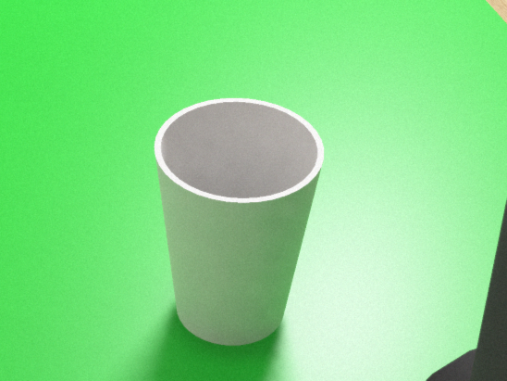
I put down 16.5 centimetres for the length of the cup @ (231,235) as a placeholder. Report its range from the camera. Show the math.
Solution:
Real size ≈ 12.4 cm
Edges: (232, 98), (265, 337)
Size in pixels = √((265 − 232)² + (337 − 98)²) = 241 px
Focal length ≈ 1440 px
Distance = focal length × real size ÷ size in pixels = 1440 × 12.4 ÷ 241 = 74.1 cm
